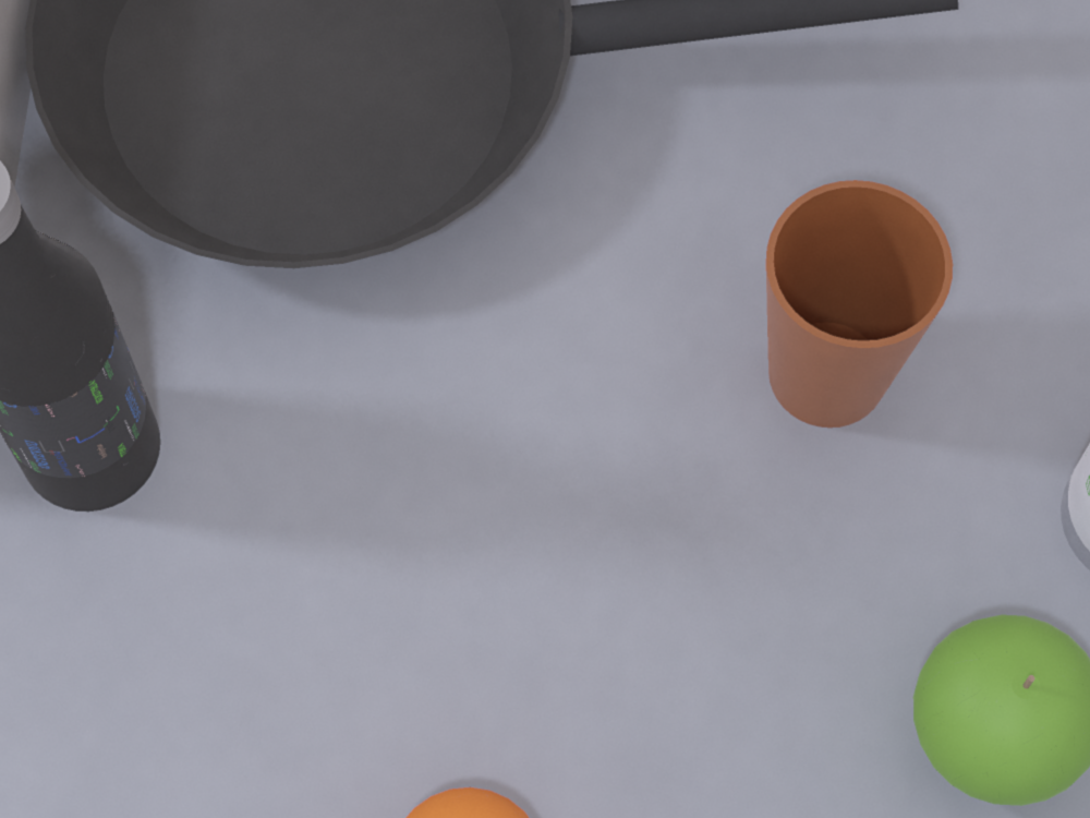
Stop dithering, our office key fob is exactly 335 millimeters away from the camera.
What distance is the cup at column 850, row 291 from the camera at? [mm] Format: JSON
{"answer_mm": 974}
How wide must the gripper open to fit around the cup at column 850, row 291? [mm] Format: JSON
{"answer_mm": 71}
